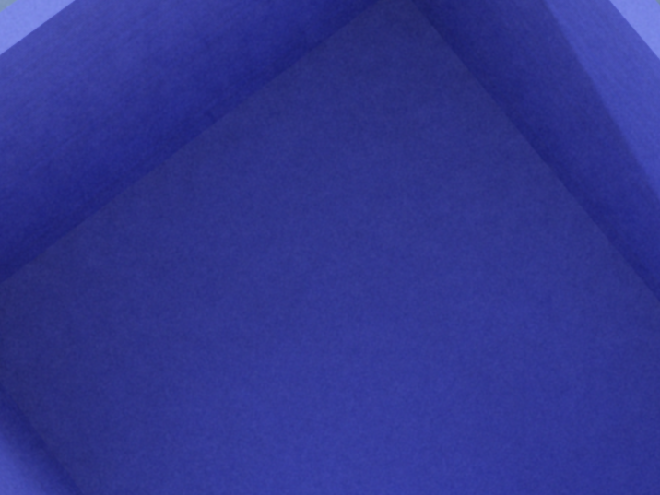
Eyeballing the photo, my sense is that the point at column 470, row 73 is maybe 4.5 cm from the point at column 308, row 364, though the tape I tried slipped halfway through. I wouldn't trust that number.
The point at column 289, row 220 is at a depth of 28 cm.
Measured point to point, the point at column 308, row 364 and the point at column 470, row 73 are 5.6 cm apart.
